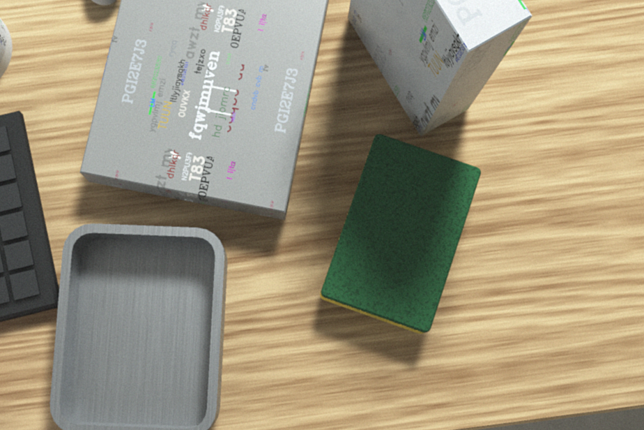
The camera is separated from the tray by 64 centimetres.
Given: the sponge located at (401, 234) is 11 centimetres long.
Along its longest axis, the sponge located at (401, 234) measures 11 centimetres.
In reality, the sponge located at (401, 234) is 7 centimetres wide.
